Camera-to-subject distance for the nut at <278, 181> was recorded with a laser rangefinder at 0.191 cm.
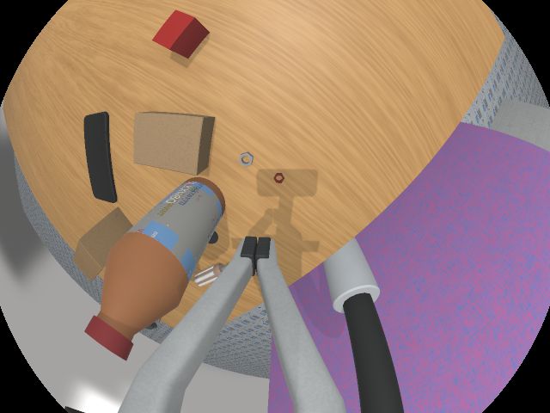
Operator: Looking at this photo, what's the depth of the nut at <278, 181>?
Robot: About 0.191 meters, going by the photo. Is 0.191 cm a typo?
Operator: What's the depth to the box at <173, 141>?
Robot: roughly 0.144 meters
